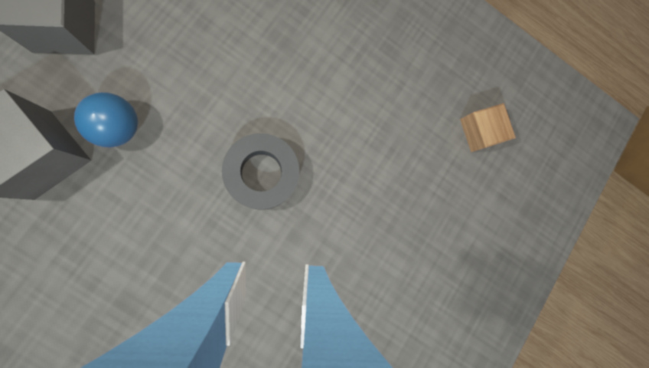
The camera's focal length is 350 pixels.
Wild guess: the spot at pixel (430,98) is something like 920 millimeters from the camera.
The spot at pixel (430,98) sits 321 millimeters from the camera.
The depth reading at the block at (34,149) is 223 millimeters.
